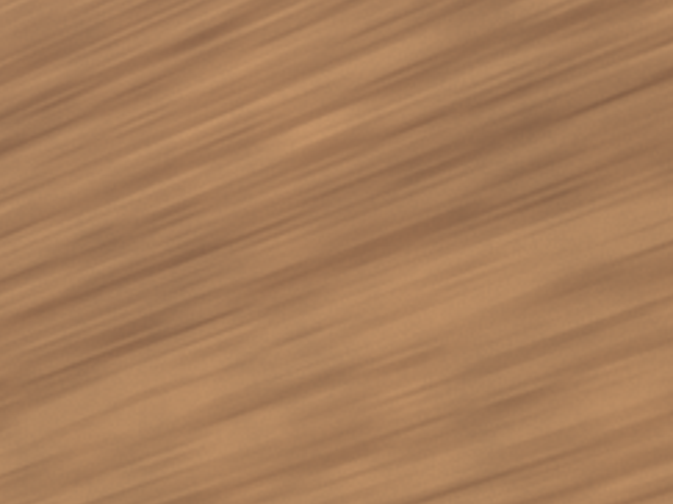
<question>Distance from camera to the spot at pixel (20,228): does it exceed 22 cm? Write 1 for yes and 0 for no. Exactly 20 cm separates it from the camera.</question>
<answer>0</answer>
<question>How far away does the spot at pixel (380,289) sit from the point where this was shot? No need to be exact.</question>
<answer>19 cm</answer>
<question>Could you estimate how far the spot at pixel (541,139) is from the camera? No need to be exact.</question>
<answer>19 cm</answer>
